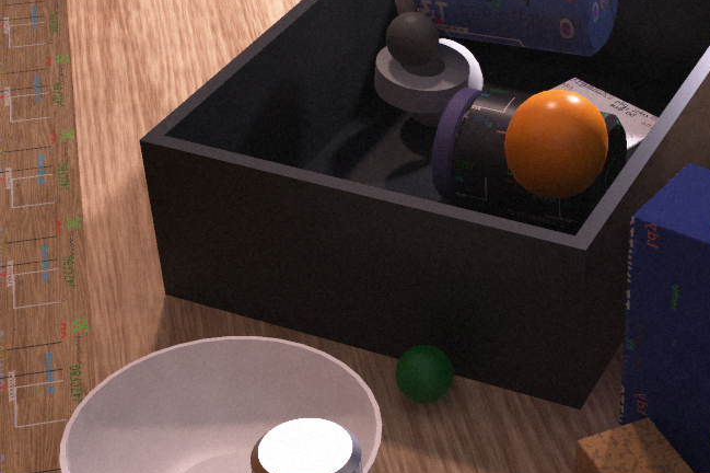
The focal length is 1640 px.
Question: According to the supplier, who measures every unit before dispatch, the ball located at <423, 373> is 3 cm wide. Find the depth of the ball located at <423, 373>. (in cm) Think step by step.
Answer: Real size = 3.0 cm (from the question)
Opposite edges: (403, 394), (444, 354)
Size in the image = √((444 - 403)² + (394 - 354)²) = 57 px
Depth = focal length × real size / size in the image = 1640 × 3.0 / 57 = 86.3 cm
